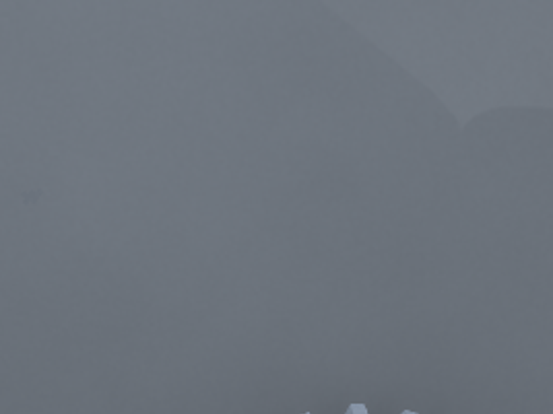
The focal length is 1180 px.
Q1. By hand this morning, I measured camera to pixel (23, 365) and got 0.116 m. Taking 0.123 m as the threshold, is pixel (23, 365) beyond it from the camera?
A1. no

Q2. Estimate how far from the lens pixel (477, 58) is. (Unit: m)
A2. 0.113

